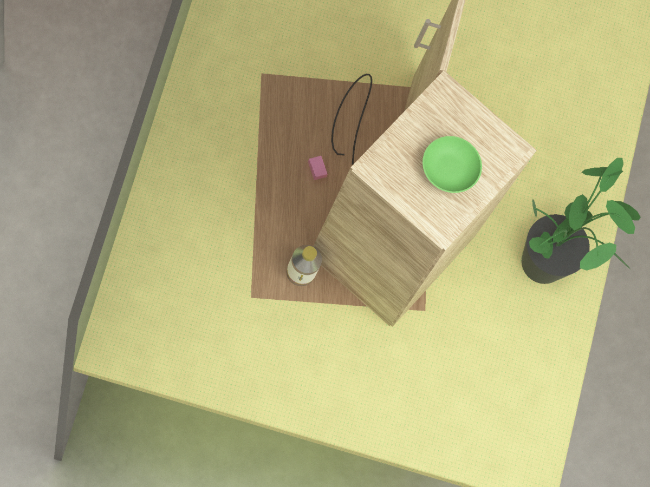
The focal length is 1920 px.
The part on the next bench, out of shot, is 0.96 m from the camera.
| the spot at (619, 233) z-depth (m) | 5.4 |
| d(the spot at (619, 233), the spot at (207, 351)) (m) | 1.7 |
